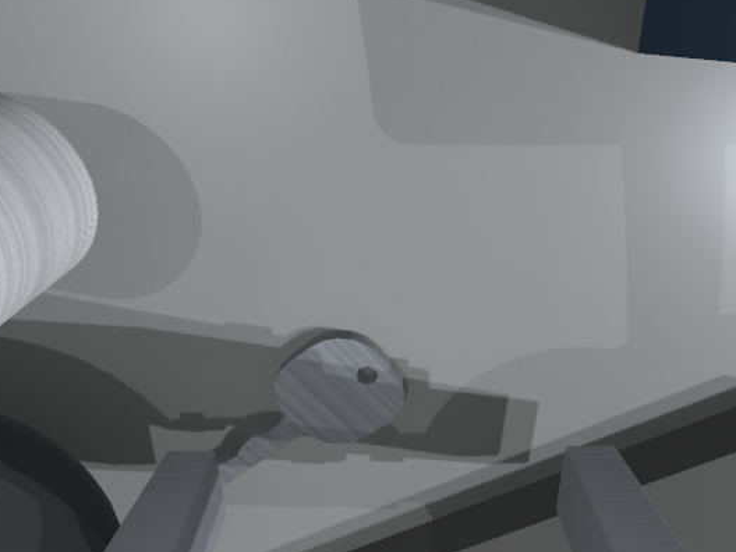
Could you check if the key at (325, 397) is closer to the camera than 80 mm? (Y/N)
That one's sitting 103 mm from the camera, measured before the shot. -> N
